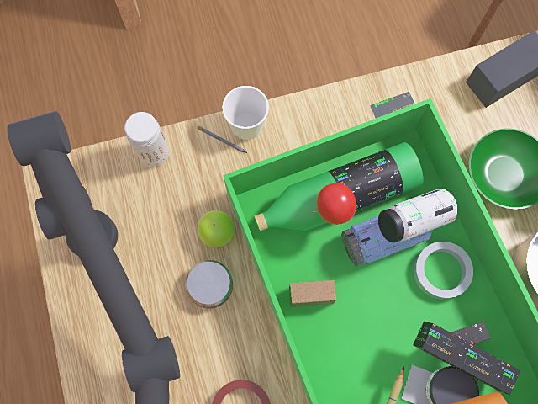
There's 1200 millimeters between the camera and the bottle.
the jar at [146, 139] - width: 58 millimeters.
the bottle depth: 1200 millimeters.
